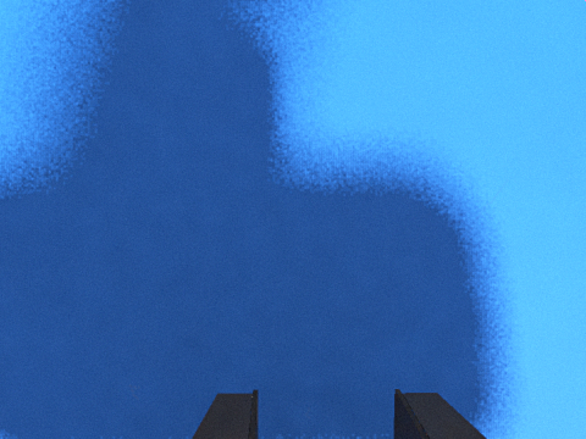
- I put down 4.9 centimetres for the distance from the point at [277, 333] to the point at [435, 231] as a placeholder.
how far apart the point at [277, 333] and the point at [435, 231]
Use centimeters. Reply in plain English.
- Between the point at [277, 333] and the point at [435, 231], the distance is 4.3 centimetres.
